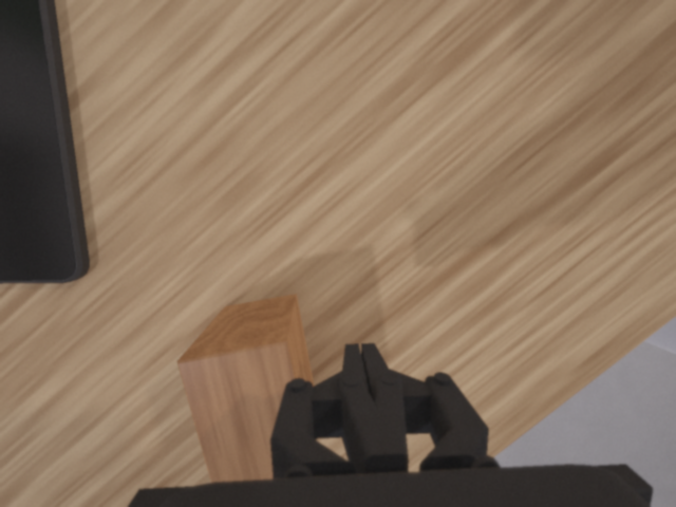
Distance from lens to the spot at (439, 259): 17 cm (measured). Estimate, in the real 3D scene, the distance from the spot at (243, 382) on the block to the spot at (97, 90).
15.6 cm.

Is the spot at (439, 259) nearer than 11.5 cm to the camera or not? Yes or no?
No.

